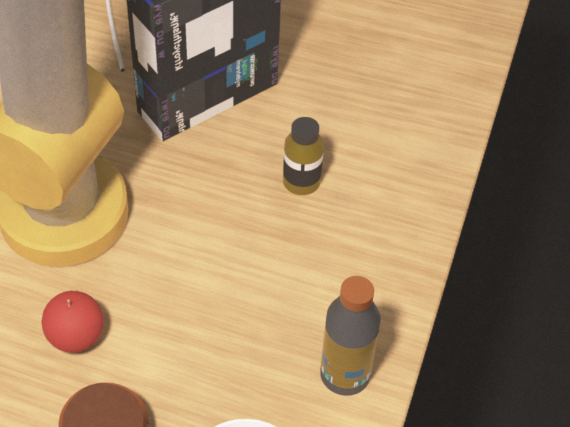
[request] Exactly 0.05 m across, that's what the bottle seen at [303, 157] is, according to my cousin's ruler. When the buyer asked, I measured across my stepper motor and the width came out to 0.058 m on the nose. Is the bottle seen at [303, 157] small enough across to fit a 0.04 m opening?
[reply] no
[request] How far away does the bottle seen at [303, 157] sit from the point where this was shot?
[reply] around 1.51 m
